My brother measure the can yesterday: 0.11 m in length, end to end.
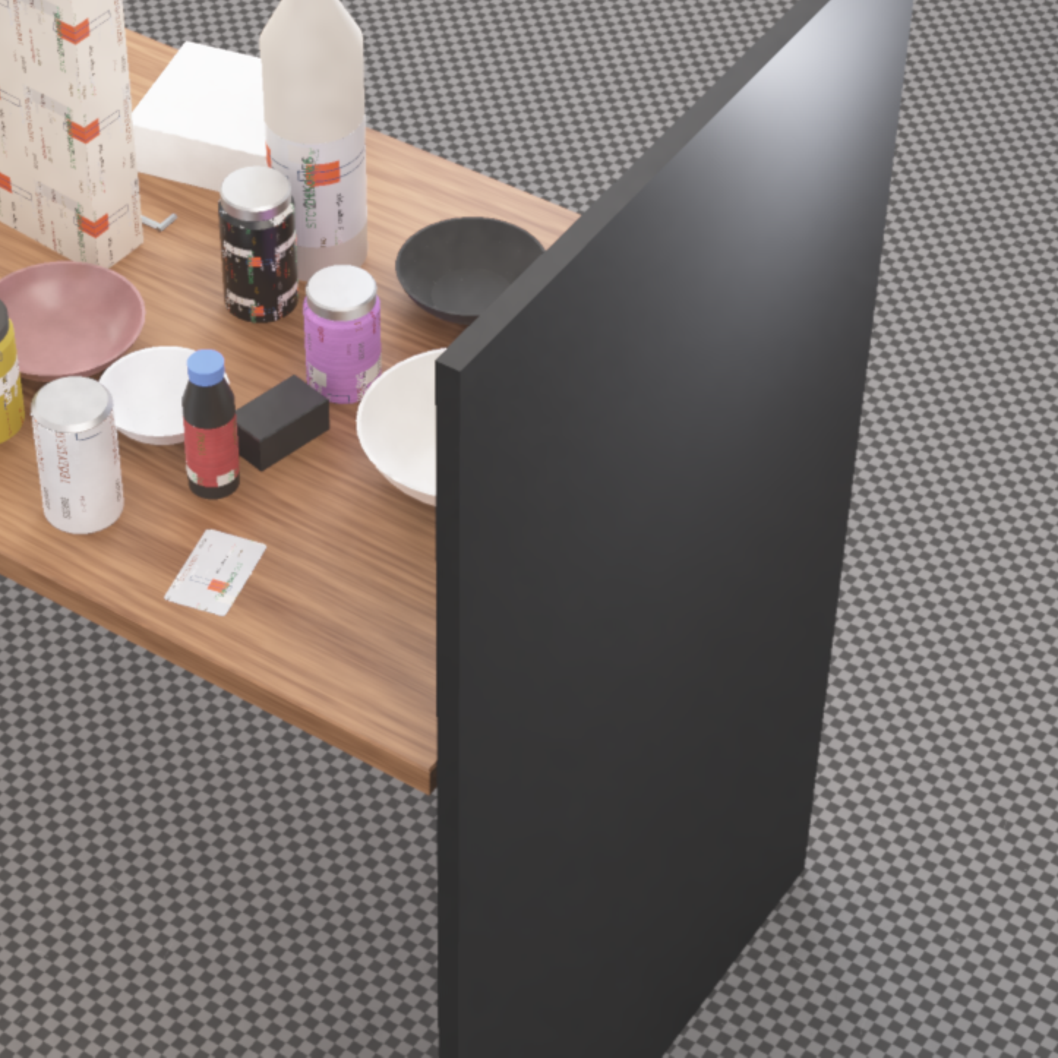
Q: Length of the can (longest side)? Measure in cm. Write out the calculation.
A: Physical size ≈ 11.0 cm (as stated)
No estimate is needed, so the answer is 11.0 cm.
